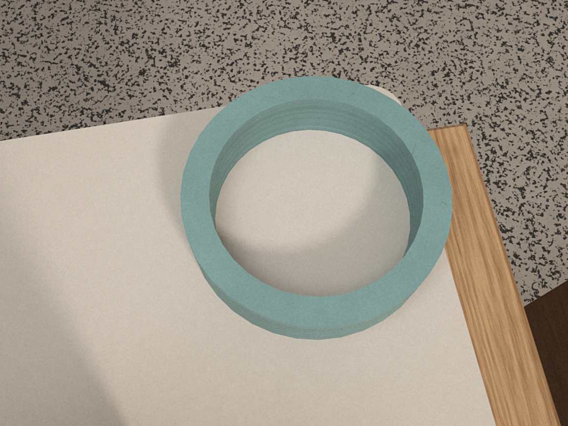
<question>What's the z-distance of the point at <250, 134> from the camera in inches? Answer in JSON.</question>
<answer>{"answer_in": 9.5}</answer>
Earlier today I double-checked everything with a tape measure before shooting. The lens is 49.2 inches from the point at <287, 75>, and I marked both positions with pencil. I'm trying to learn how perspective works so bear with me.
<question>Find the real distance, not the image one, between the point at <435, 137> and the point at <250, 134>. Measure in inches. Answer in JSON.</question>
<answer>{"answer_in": 2.8}</answer>
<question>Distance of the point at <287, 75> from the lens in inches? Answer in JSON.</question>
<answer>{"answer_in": 49.2}</answer>
